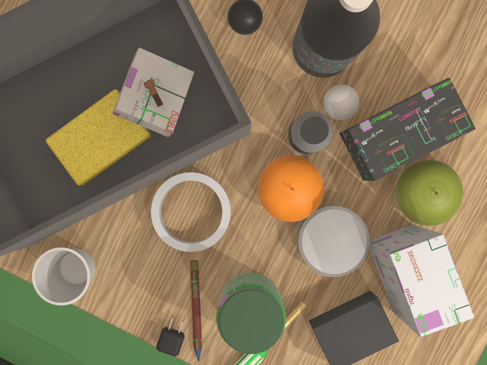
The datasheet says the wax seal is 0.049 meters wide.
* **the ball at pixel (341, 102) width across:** 0.042 meters
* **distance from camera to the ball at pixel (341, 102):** 0.941 meters
